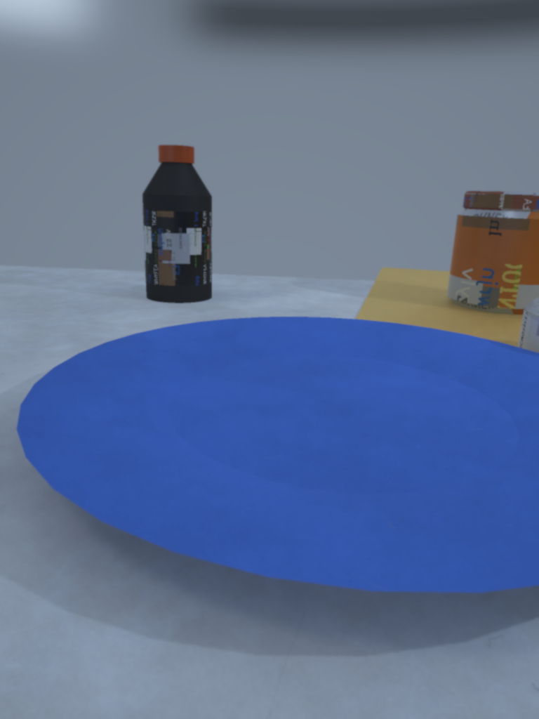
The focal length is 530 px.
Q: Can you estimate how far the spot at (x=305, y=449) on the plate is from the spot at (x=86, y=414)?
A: 8.1 cm
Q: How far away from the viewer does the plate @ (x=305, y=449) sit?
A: 18.9 cm
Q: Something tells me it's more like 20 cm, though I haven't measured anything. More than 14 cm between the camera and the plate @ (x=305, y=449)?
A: Yes
